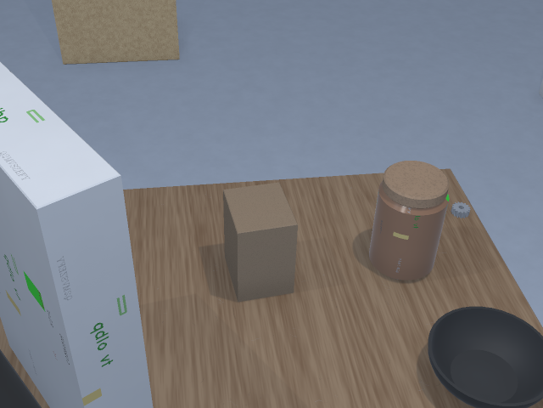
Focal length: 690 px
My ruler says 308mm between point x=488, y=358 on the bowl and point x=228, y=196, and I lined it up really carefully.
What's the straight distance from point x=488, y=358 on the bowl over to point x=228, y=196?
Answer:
Based on your figure, 308mm.
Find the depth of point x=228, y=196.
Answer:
The camera is 726mm from point x=228, y=196.
